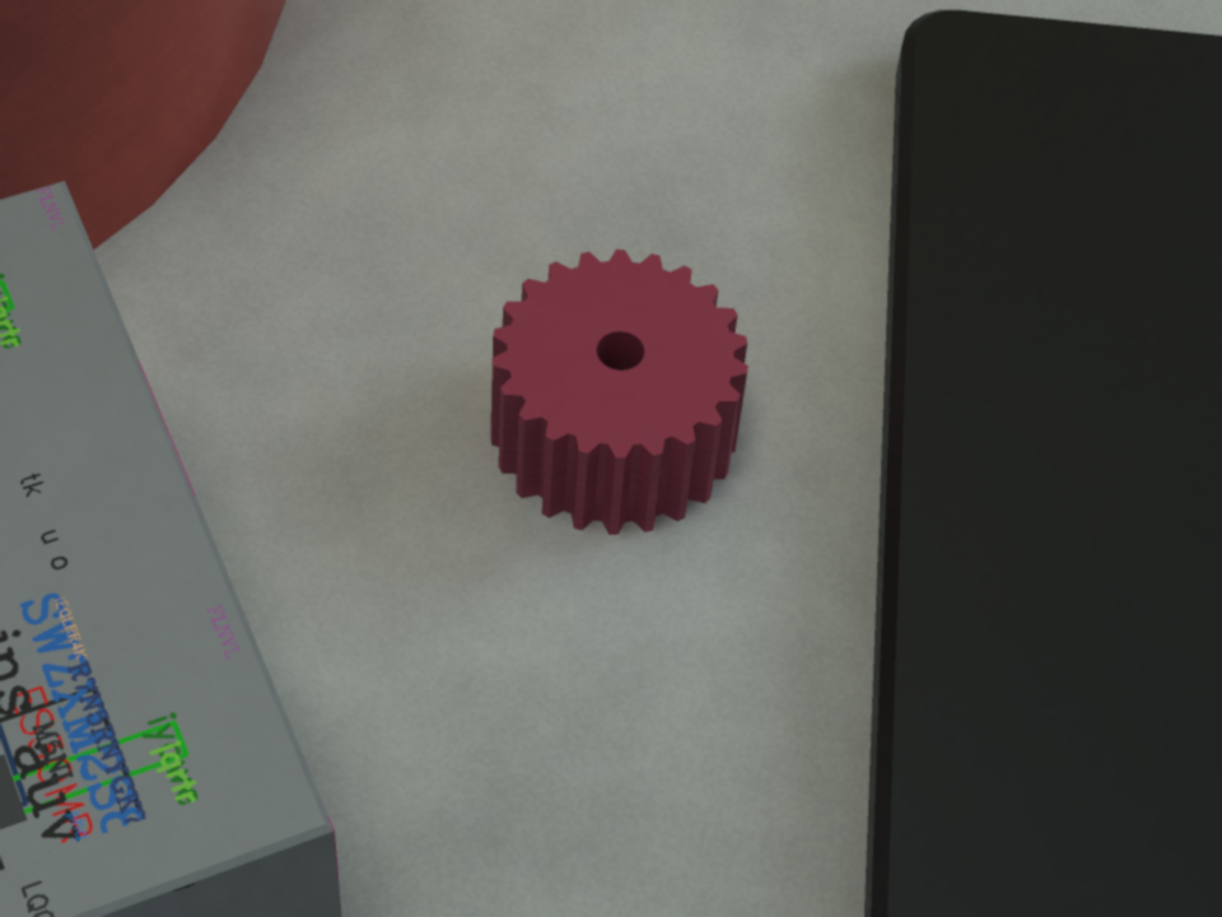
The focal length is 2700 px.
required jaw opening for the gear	3.7 cm
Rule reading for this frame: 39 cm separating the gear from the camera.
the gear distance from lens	39 cm
